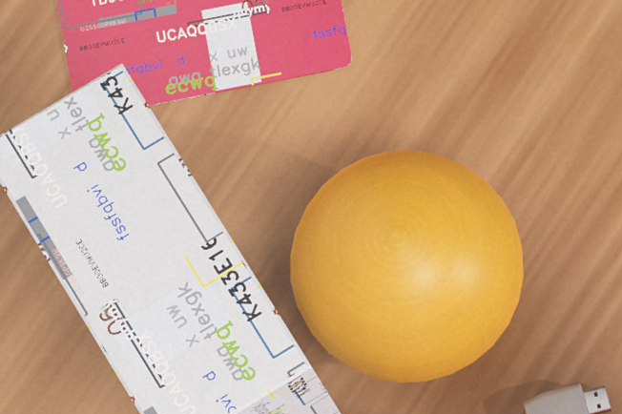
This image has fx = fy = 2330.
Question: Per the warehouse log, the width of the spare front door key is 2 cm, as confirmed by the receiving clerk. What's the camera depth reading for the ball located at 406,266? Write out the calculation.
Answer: True size ≈ 6.5 cm
Opposite edges: (304, 319), (508, 212)
Apparent size = √((508 - 304)² + (319 - 212)²) = 230 px
Distance from the camera = focal length × true size / apparent size = 2330 × 6.5 / 230 = 65.8 cm
